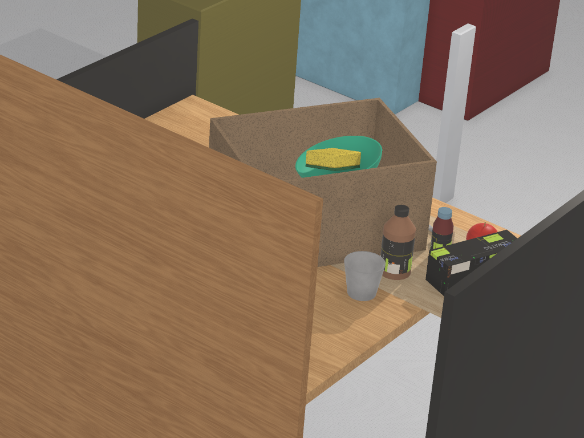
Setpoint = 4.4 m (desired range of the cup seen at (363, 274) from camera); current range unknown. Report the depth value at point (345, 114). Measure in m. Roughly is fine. 3.8
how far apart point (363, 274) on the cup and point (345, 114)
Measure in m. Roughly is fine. 0.5
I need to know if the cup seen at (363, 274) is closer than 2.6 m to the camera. no
